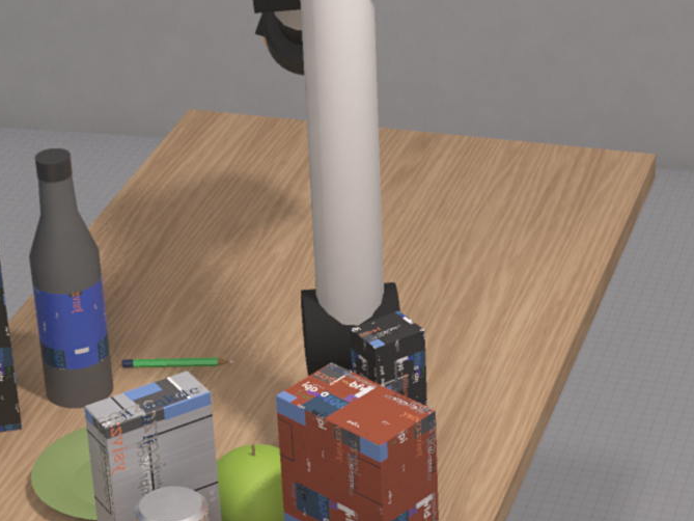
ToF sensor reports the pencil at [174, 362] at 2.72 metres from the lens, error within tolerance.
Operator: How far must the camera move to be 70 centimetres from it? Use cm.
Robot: 202 centimetres
